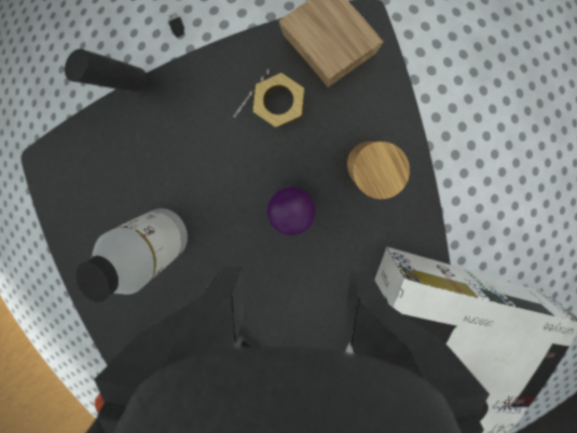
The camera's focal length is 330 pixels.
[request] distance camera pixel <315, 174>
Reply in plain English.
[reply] The distance from the camera to pixel <315, 174> is 0.278 metres.
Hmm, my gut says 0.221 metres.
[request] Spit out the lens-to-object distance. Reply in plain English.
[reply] Relative to the camera, pixel <315, 174> sits at a depth of 0.278 metres.
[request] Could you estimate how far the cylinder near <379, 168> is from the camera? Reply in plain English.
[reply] The distance between the lens and the cylinder near <379, 168> is 0.22 metres.
